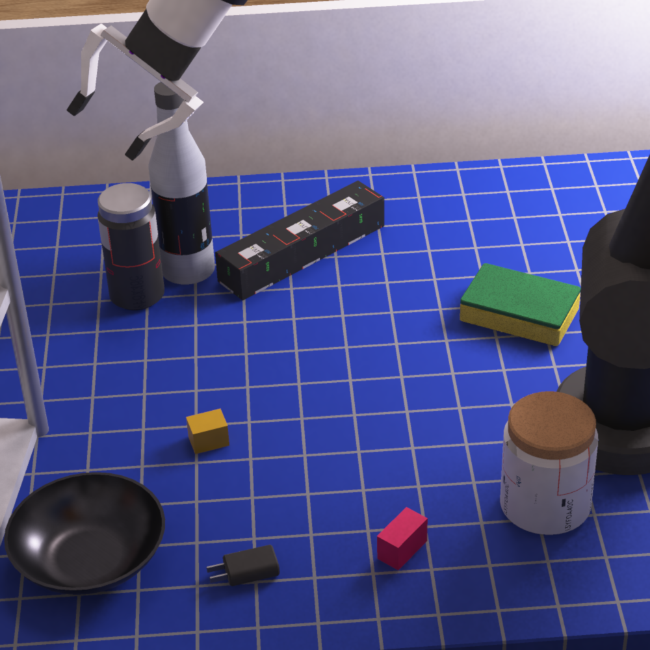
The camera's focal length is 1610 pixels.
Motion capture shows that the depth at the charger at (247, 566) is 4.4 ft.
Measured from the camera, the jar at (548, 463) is 4.3 ft away.
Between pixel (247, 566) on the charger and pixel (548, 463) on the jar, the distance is 0.9 ft.
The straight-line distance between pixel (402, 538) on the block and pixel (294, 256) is 1.4 ft.
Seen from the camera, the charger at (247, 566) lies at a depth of 4.4 ft.
